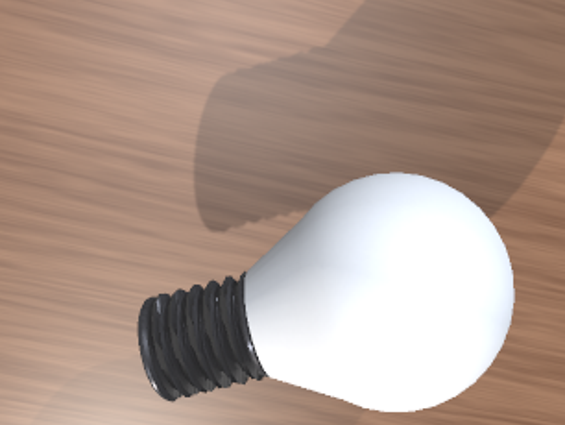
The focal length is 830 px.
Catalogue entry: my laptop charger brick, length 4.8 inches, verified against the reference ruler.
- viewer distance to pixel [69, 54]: 5.2 inches.
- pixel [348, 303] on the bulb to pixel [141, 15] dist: 2.1 inches.
